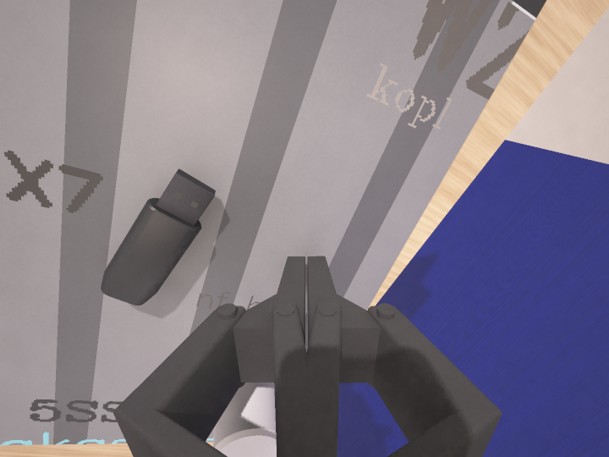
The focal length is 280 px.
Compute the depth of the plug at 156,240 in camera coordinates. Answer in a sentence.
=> The plug at 156,240 sits 8.4 cm from the camera.
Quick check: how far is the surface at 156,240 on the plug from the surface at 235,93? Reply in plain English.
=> Straight-line distance, the surface at 156,240 on the plug to the surface at 235,93: 4.8 cm.
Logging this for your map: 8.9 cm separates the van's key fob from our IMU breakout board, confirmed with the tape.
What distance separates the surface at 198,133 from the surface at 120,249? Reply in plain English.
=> Straight-line distance, the surface at 198,133 to the surface at 120,249: 4.2 cm.
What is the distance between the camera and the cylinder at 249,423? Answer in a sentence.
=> The cylinder at 249,423 has a depth from the camera of 8.5 cm.
